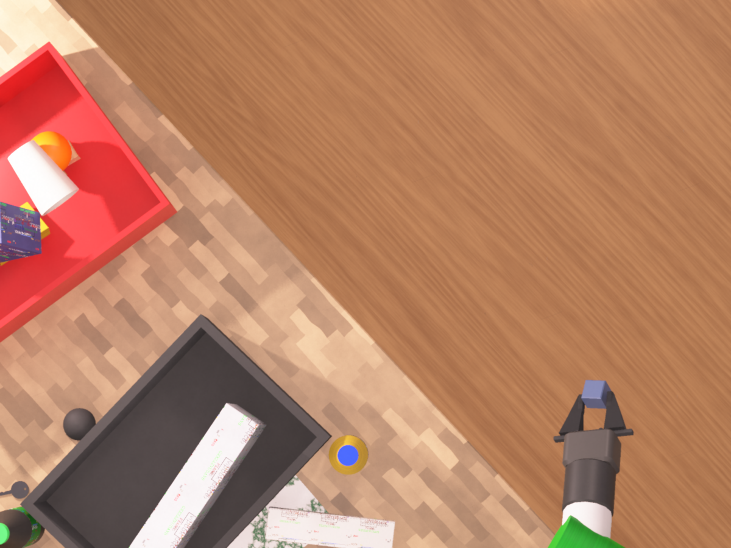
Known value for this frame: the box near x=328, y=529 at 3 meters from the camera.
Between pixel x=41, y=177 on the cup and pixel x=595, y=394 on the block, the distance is 0.85 meters.
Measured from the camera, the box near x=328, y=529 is 3 meters away.
